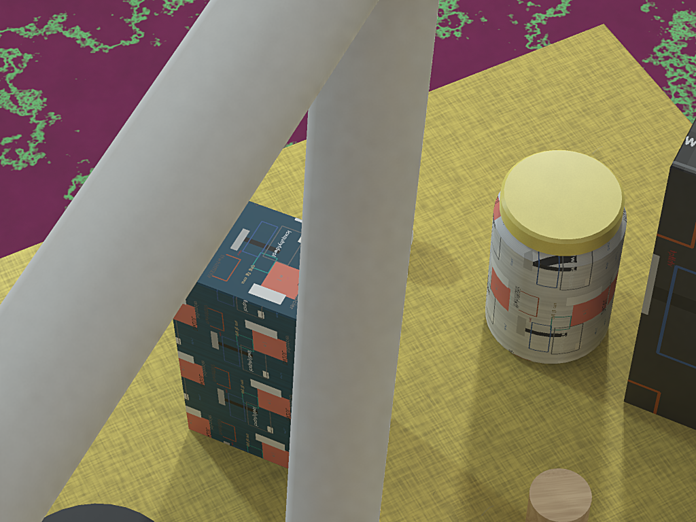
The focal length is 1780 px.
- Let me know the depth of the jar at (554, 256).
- 105 centimeters
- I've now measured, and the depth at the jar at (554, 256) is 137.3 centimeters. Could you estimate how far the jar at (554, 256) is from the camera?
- 137.3 centimeters
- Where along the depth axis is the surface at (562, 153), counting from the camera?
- 141.2 centimeters
